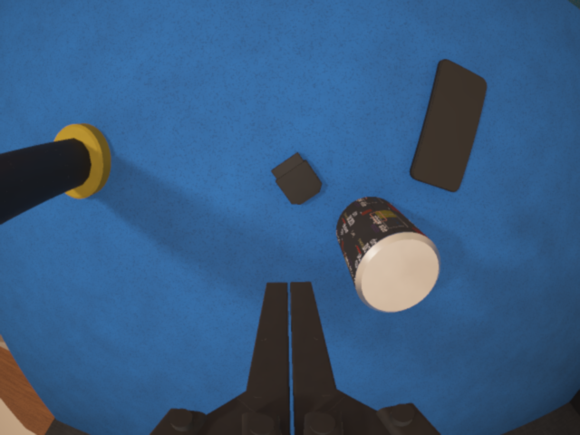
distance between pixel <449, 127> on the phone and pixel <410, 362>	349 millimetres.
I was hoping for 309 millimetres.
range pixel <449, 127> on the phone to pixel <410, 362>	349 millimetres.
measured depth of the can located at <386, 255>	205 millimetres.
